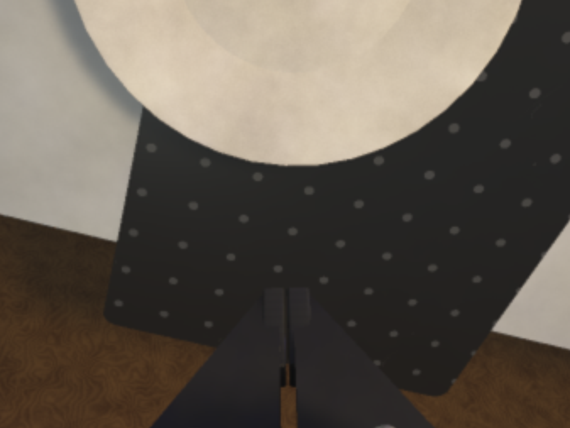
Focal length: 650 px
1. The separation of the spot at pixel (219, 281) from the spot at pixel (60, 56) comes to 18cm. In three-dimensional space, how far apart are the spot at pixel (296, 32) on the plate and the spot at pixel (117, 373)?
49.8cm
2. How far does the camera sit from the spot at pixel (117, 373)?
71.4cm.
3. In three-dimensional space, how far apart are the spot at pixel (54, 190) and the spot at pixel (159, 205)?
It comes to 6.7cm.
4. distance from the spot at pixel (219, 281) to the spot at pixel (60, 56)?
It comes to 18cm.
